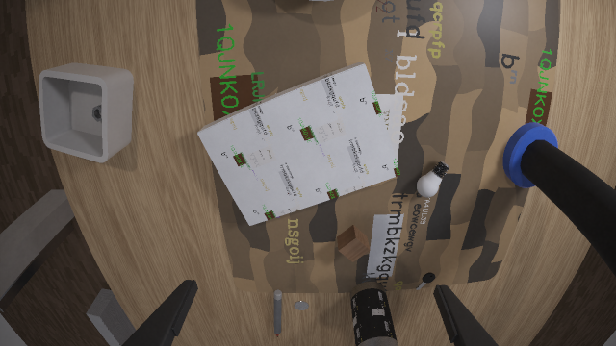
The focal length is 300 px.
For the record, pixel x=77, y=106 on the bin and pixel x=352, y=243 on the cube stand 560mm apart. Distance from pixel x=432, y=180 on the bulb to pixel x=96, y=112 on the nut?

583mm

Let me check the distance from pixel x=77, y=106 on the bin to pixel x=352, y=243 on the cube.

560mm

